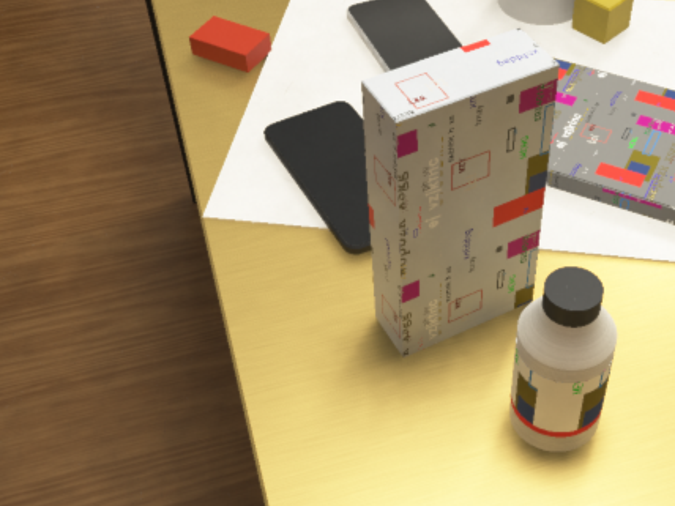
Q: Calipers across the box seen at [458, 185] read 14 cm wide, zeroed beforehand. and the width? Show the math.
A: Physical span: about 14.0 cm, as given
Answer: 14.0 cm
